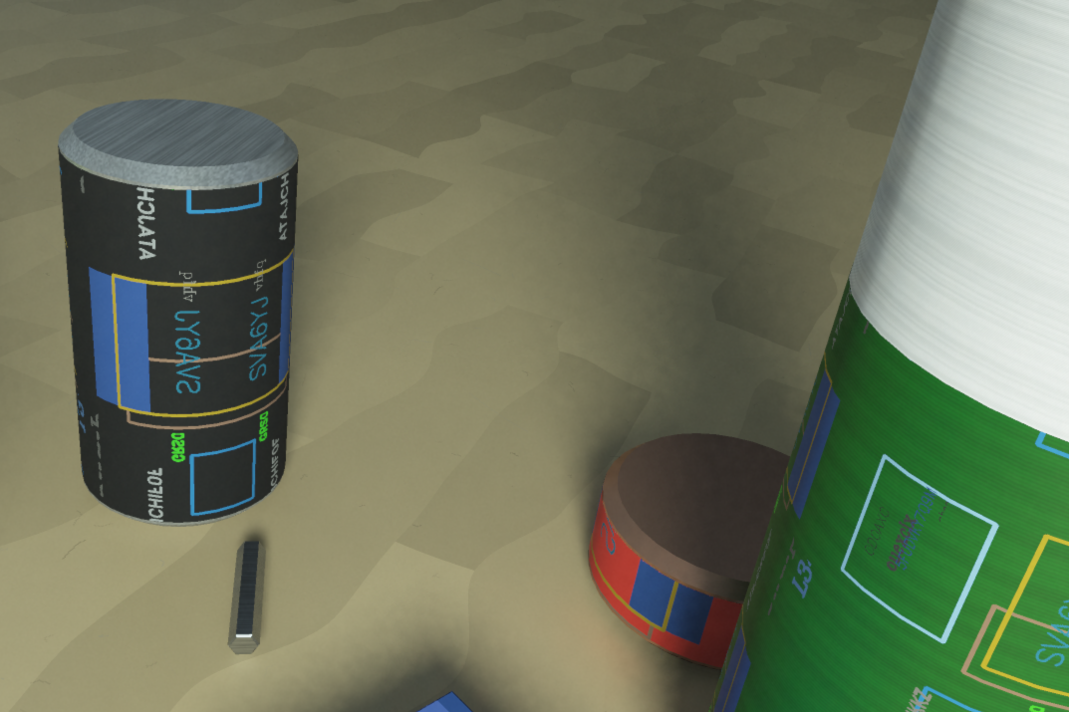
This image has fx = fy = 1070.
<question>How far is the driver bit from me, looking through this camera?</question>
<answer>0.309 metres</answer>
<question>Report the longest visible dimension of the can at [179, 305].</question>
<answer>0.132 metres</answer>
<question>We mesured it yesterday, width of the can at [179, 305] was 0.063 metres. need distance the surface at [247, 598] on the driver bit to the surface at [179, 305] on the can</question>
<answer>0.086 metres</answer>
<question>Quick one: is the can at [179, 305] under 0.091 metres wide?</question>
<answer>yes</answer>
